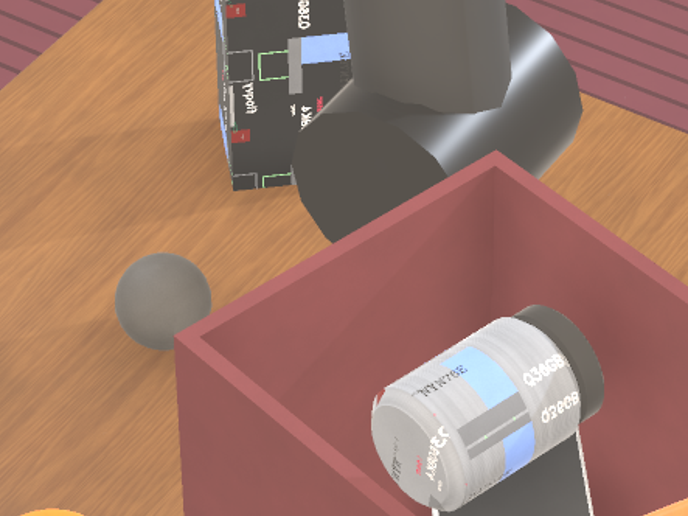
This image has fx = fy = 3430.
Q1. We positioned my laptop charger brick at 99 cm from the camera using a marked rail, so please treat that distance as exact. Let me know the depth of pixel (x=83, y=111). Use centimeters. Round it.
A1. 204 cm

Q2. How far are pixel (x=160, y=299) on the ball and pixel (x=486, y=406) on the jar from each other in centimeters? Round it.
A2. 32 cm

